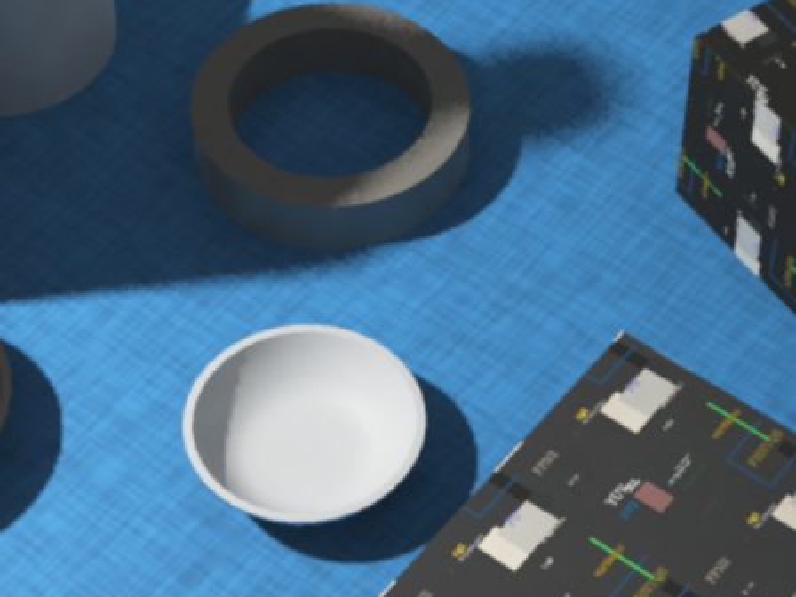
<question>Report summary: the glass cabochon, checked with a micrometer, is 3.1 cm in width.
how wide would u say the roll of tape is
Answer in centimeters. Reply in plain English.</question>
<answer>I'd estimate 10.1 centimetres.</answer>
